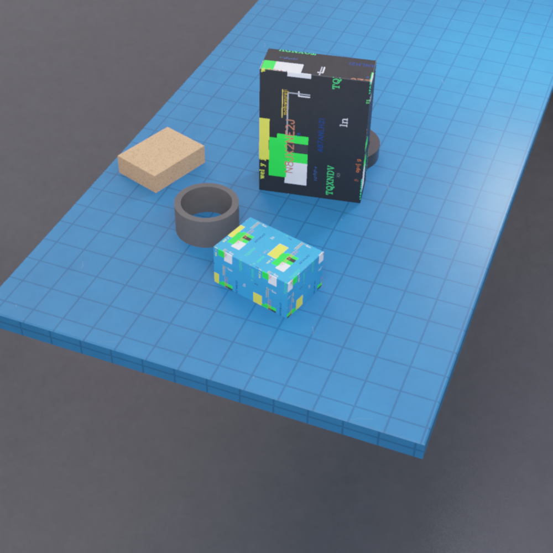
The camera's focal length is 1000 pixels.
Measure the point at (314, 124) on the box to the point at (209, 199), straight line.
0.6 feet.

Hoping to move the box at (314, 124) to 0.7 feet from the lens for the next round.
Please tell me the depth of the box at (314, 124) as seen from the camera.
4.8 feet.

